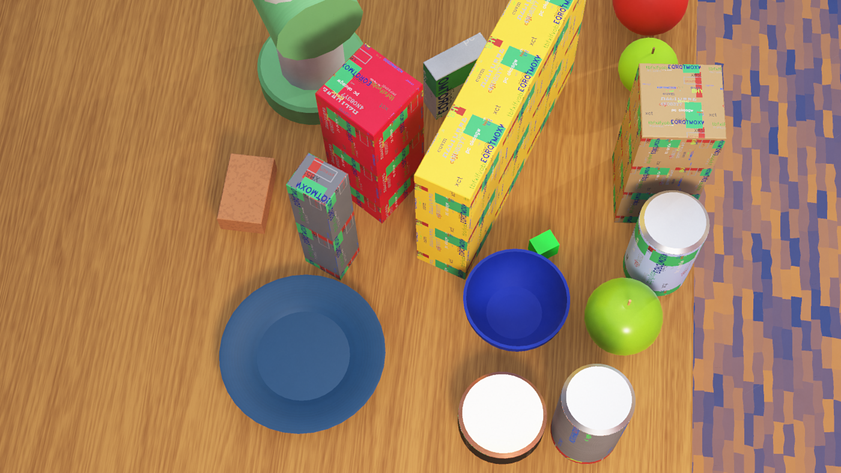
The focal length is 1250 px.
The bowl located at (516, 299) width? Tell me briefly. 10.4 cm
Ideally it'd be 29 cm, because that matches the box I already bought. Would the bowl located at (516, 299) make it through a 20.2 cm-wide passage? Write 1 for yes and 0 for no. 1
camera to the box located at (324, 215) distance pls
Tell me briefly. It's roughly 113.6 cm from the lens.
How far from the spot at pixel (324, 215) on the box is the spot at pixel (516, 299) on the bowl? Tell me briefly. roughly 24.2 cm
